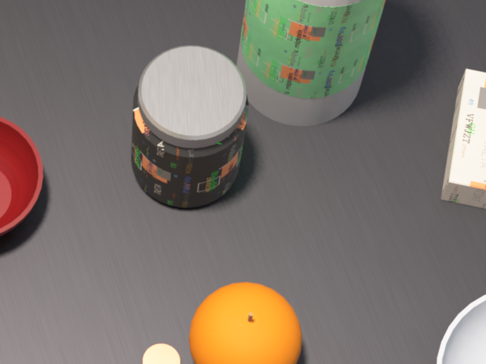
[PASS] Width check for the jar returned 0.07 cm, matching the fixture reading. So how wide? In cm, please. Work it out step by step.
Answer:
0.07 cm can't be right, so I'll go by the picture.
Distance: about 101.4 cm
Edge pixels: (132, 124), (245, 128)
Apparent size = sqrt((245 - 132)^2 + (128 - 124)^2) = 113 px
Focal length: about 1600 px
Real size = distance * apparent size / focal length = 101.4 * 113 / 1600 = 7.2 cm
